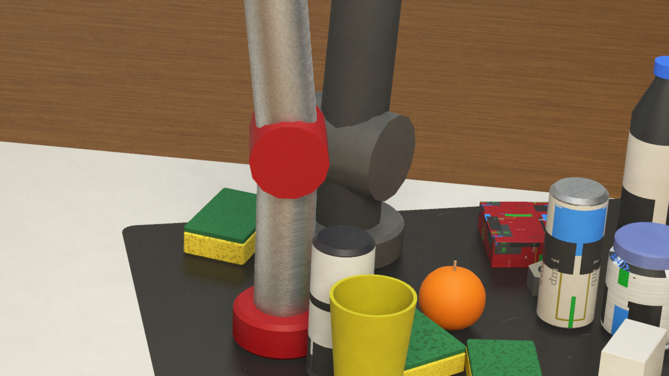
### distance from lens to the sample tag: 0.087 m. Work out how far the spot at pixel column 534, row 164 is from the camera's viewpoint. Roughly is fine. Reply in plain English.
The spot at pixel column 534, row 164 has a depth from the camera of 4 m.

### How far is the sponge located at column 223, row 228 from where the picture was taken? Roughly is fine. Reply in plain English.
In camera coordinates, the sponge located at column 223, row 228 has a depth of 1.7 m.

